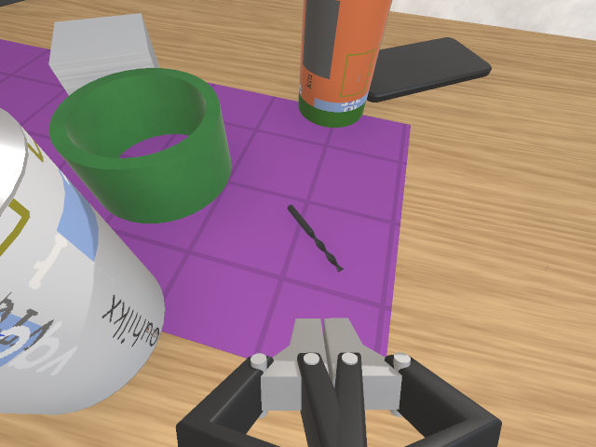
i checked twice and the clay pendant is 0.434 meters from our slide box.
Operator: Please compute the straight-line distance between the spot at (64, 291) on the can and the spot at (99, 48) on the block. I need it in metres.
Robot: 0.18 meters
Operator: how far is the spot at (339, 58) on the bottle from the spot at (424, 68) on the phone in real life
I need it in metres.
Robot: 0.137 meters
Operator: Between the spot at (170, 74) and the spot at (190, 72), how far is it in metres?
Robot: 0.102 meters
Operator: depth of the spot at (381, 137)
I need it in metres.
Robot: 0.242 meters
